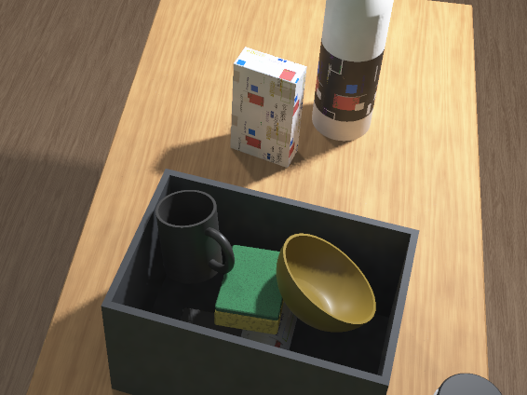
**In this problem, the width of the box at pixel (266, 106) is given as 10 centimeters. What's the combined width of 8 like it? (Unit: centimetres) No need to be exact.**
That would be 80 centimeters.

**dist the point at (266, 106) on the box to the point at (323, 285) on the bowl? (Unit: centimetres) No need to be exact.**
A string stretched from the point at (266, 106) on the box to the point at (323, 285) on the bowl would measure 31 centimeters.

